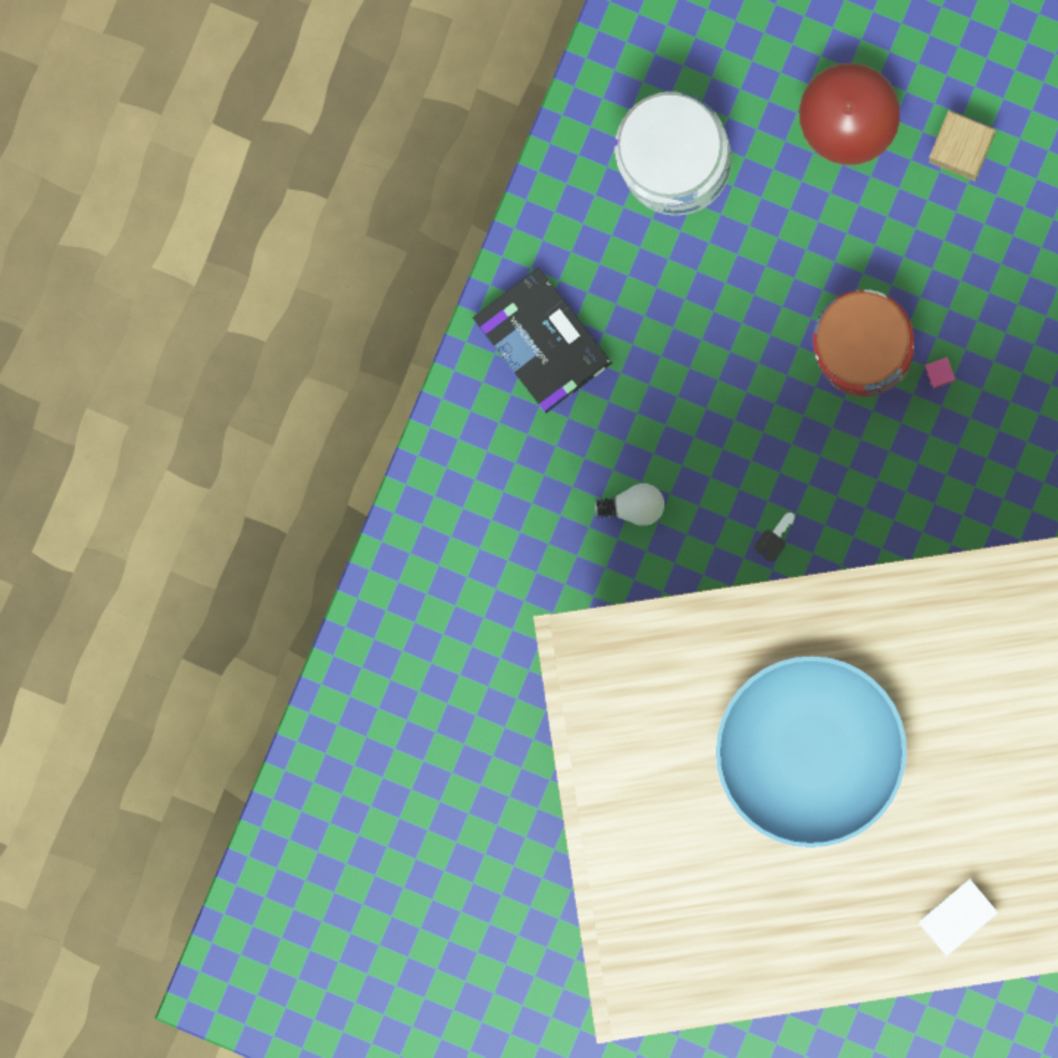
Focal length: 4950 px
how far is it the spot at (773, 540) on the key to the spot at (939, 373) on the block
0.18 metres
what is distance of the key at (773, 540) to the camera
3.89 metres
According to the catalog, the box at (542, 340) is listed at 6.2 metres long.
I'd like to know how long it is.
That 6.2 metres doesn't fit this picture. I'd estimate 0.09 metres.
